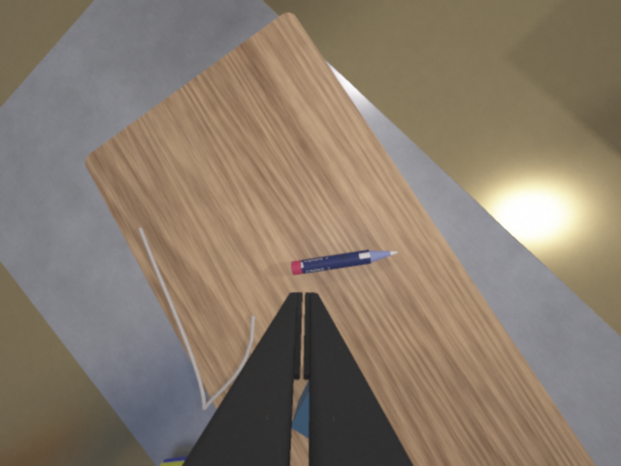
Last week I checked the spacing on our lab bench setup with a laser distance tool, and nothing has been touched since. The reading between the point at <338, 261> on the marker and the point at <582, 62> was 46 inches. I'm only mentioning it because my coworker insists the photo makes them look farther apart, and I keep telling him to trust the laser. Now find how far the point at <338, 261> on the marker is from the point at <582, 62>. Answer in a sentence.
It's 46 inches.
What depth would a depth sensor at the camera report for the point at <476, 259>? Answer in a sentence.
The camera is 9.5 inches from the point at <476, 259>.
